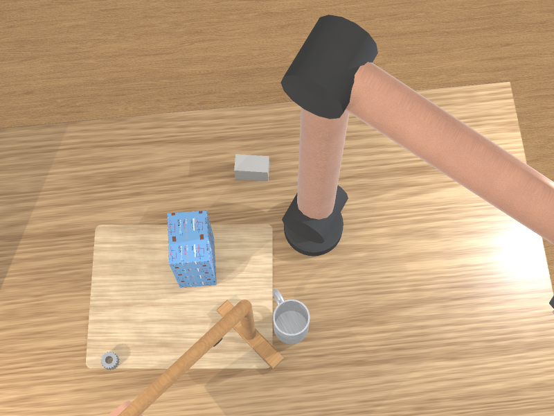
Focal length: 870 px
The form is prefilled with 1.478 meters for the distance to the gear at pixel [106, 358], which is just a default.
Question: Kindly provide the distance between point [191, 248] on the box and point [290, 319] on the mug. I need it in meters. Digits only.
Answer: 0.268

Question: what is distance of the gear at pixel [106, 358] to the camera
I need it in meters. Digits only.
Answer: 1.678

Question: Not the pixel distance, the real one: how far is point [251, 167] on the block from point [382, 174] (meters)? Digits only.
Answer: 0.275

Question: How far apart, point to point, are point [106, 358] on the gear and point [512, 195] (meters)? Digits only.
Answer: 0.885

